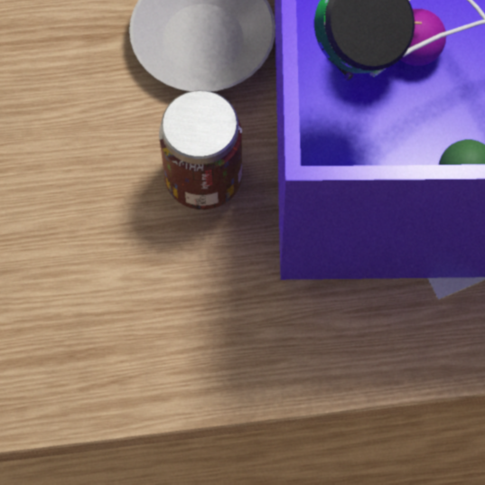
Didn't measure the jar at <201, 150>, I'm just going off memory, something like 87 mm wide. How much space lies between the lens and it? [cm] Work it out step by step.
True span: about 7.2 cm
Opposite edges: (161, 149), (241, 149)
Span in pixels = 241 - 161 = 80 px
Focal length: about 1380 px
Distance = focal length * true span / span in pixels = 1380 * 7.2 / 80 = 124.2 cm
